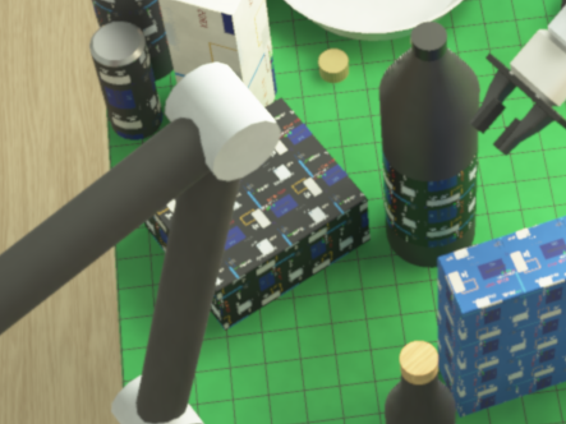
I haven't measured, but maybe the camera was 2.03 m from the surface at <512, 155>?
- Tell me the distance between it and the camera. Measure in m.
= 1.77
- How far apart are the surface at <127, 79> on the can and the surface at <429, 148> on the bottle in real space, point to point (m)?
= 0.34
